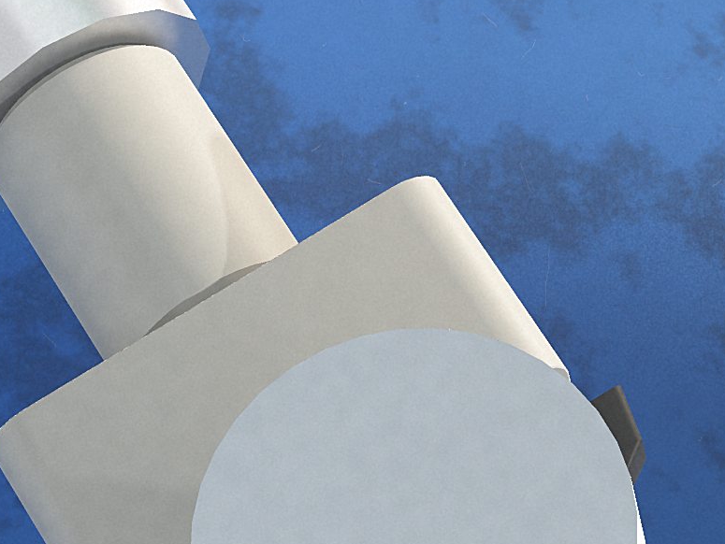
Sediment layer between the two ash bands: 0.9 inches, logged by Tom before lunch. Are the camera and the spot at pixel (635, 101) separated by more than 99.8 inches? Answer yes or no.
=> No.
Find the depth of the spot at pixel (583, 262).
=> It's 80.3 inches away.
